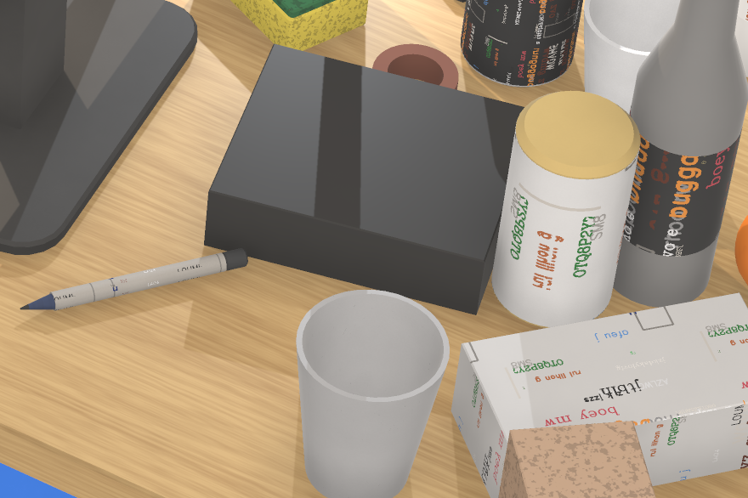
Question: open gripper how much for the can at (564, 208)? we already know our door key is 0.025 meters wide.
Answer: 0.06 meters

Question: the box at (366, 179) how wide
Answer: 0.15 meters

